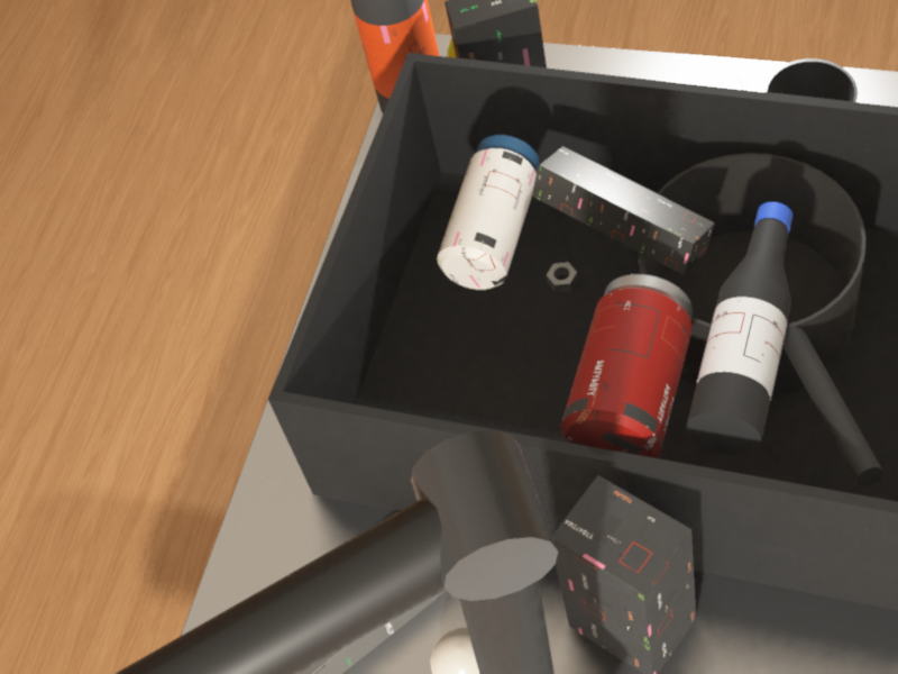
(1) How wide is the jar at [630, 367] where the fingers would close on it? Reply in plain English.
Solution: That'd be about 8.2 centimeters.
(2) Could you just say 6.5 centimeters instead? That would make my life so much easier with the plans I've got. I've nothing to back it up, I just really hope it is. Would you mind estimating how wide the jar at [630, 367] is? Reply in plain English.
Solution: Somewhere near 8.2 centimeters.
